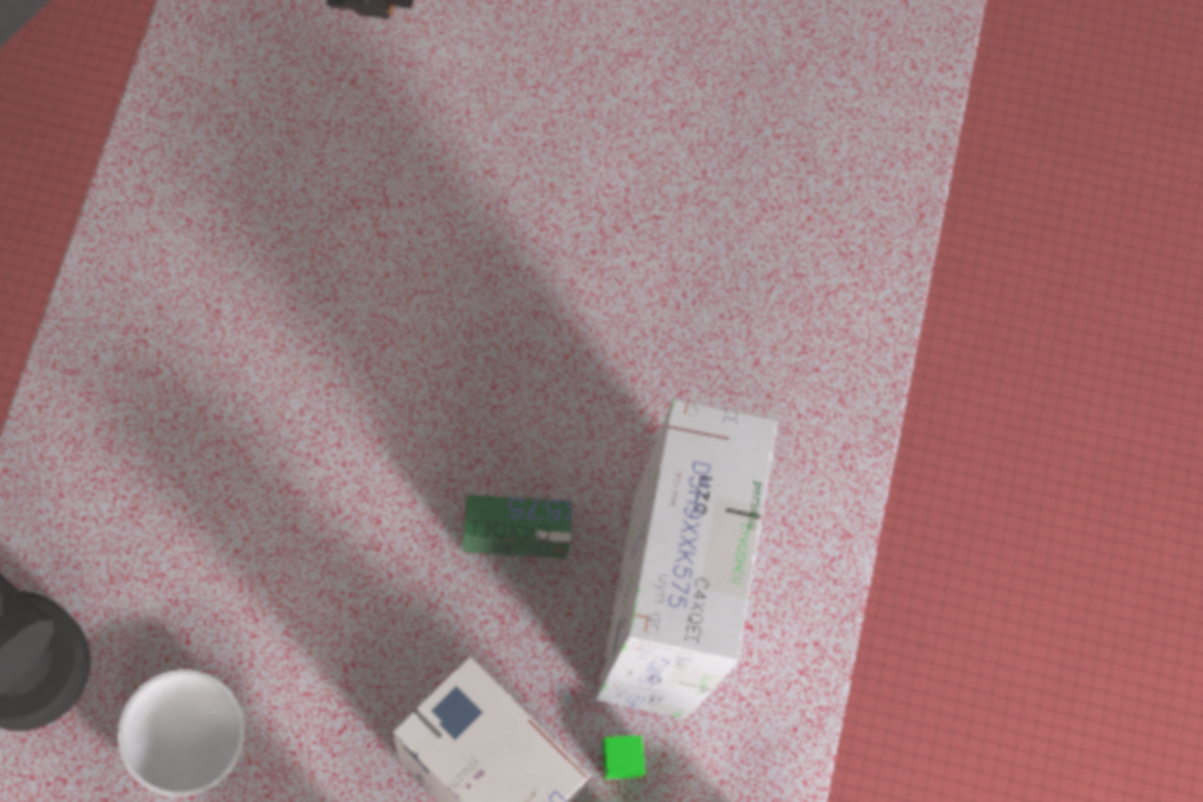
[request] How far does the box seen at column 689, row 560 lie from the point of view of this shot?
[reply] 93.8 cm
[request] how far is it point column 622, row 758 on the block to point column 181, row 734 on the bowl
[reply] 29.4 cm
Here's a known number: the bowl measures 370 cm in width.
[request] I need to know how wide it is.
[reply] About 8.2 cm, going by the photo. Is 370 cm a typo?
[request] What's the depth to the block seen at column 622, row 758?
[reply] 109.2 cm
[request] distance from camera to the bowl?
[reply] 112 cm
